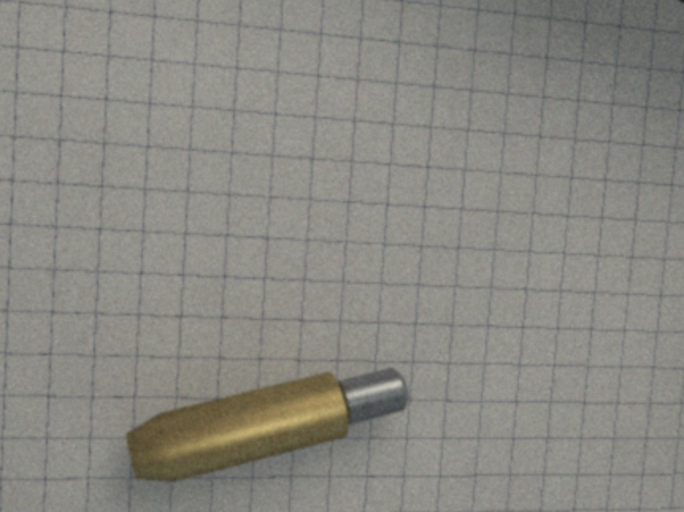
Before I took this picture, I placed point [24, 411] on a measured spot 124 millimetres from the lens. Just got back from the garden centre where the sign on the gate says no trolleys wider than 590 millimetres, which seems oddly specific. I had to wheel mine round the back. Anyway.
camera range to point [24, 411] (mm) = 124
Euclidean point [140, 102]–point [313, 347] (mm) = 46
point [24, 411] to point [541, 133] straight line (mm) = 91
